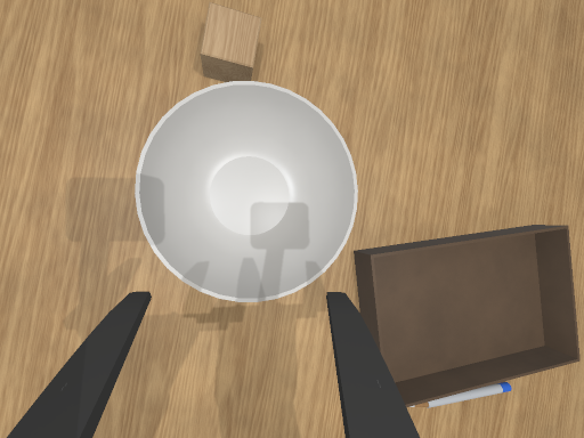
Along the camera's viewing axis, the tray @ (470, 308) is 334 millimetres out.
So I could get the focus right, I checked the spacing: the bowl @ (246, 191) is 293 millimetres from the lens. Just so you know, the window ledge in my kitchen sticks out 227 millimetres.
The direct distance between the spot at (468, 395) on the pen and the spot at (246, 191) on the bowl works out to 328 millimetres.
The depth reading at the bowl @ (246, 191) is 293 millimetres.
